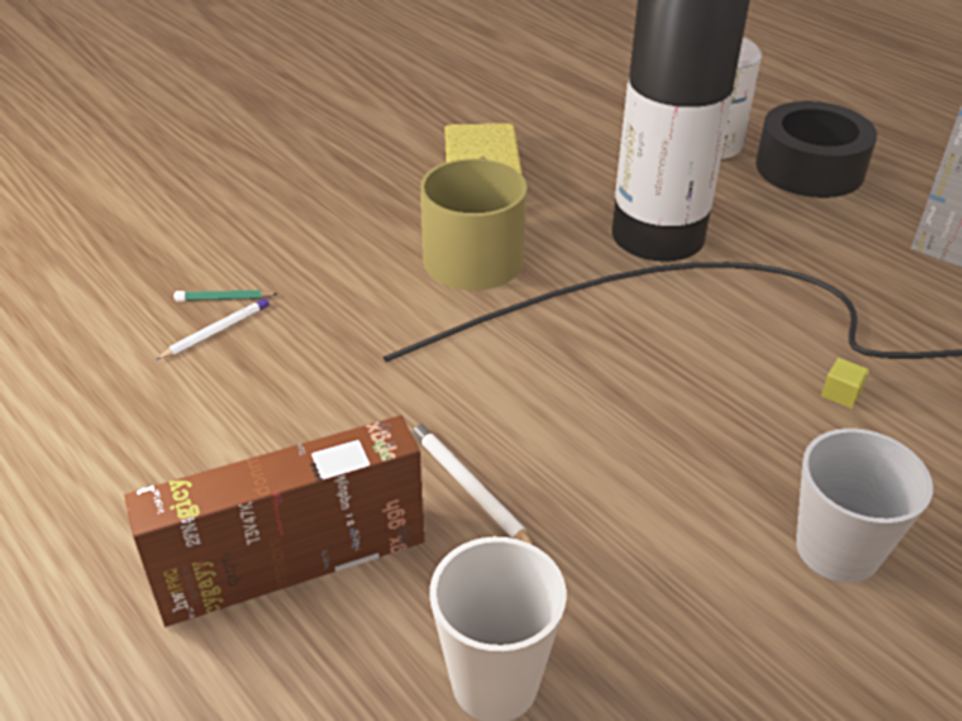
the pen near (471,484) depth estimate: 720 mm
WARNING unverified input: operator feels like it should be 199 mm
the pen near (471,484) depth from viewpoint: 720 mm
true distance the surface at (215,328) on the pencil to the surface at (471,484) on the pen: 274 mm
